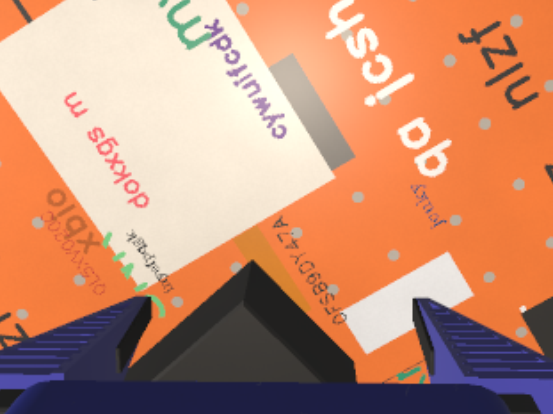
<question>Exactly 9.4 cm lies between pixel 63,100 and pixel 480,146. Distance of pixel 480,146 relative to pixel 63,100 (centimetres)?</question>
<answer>9.4 cm</answer>
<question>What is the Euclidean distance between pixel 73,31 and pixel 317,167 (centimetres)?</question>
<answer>About 6.1 cm</answer>
